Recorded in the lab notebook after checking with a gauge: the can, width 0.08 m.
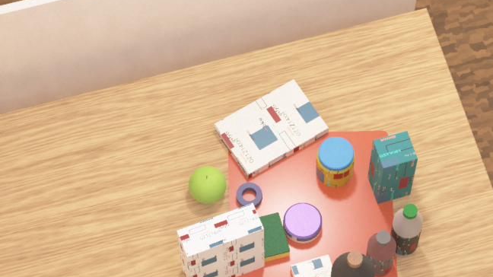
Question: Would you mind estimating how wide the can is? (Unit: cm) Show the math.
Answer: Actual size: about 8.0 cm (given)
No estimate is needed, so the answer is 8.0 cm.
